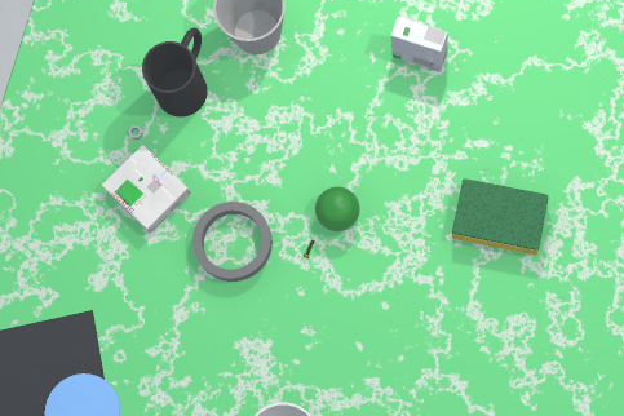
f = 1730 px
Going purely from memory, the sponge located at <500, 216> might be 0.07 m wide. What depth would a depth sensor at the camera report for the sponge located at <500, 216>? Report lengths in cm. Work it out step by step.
Physical size ≈ 7.7 cm
Endpoints: (494, 245), (506, 186)
Apparent size = √((506 - 494)² + (245 - 186)²) = 60 px
Distance = focal length × physical size / apparent size = 1730 × 7.7 / 60 = 222.0 cm
